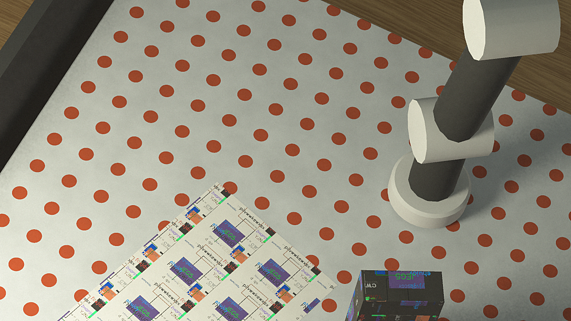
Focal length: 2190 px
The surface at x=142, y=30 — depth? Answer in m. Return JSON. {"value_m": 2.94}
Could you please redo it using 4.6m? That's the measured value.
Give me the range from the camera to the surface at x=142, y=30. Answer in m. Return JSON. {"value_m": 4.6}
